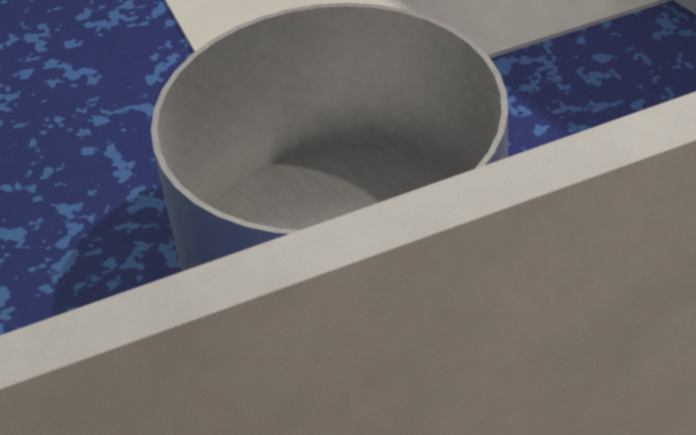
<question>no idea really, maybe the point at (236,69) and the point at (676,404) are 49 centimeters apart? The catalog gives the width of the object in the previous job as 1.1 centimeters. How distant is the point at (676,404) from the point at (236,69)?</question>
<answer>39.1 centimeters.</answer>
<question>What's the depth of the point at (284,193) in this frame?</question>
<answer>103.7 centimeters.</answer>
